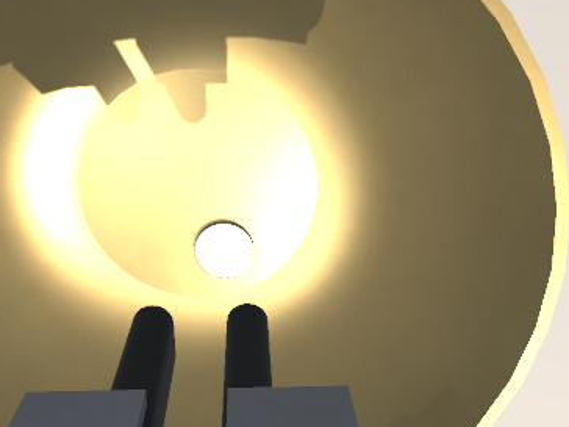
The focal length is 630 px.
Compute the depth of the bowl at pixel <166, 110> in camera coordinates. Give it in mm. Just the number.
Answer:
182
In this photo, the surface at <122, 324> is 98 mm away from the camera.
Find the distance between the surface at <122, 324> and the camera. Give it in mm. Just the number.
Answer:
98
